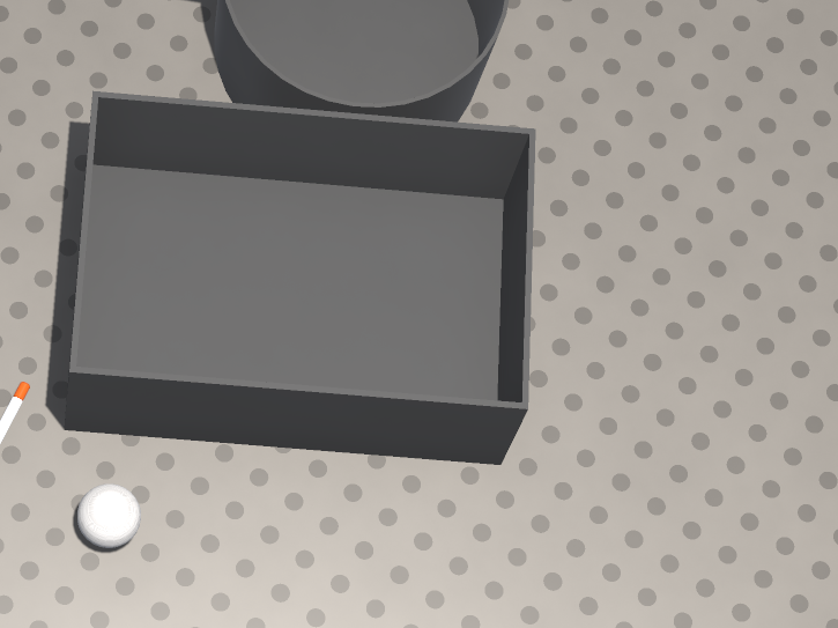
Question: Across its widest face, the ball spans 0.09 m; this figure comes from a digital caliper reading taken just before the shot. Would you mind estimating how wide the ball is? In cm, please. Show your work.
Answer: Physical span ≈ 9.0 cm (given)
So the width is 9.0 cm.
